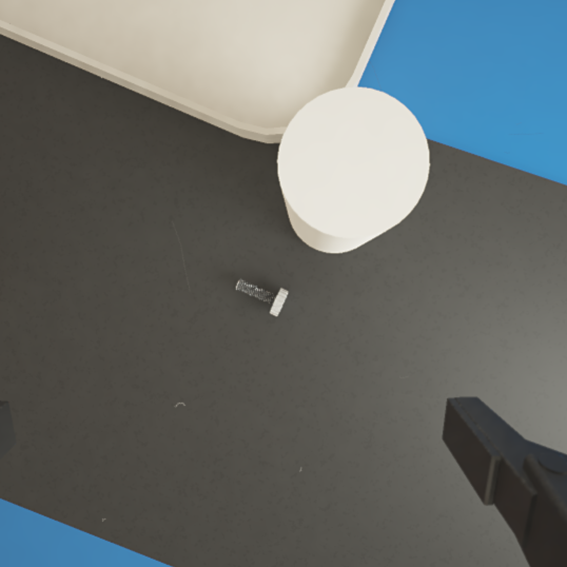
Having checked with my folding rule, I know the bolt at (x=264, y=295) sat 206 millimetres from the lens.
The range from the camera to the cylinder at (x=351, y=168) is 132 millimetres.
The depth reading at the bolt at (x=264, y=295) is 206 millimetres.
